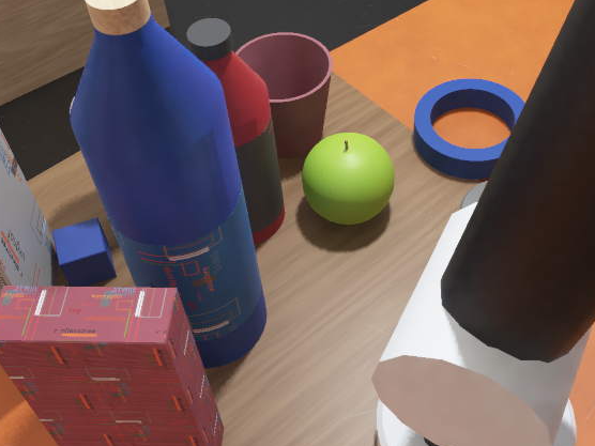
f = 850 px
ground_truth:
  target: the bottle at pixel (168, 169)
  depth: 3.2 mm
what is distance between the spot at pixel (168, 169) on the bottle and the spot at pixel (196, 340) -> 181 mm
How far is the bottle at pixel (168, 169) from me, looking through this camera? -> That 3.2 mm doesn't fit this picture. I'd estimate 476 mm.
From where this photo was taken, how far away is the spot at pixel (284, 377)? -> 639 mm
